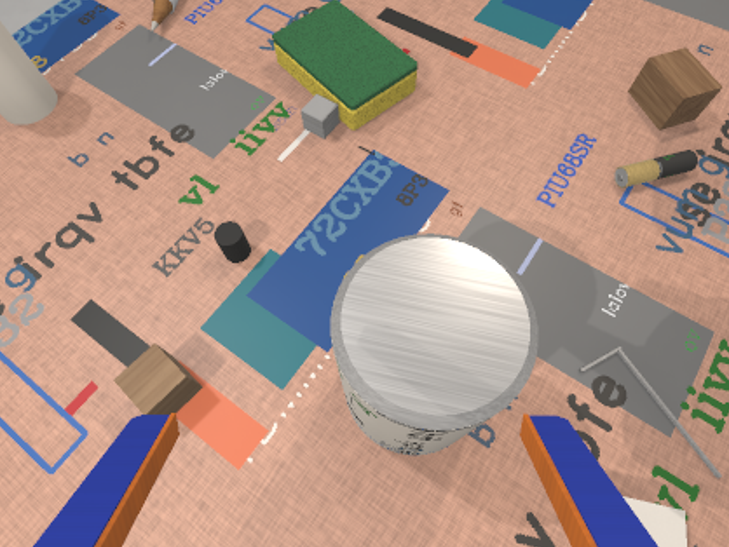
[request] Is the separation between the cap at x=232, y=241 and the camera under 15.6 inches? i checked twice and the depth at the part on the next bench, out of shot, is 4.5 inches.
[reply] yes
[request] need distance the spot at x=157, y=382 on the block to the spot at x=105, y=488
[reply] 7.2 inches
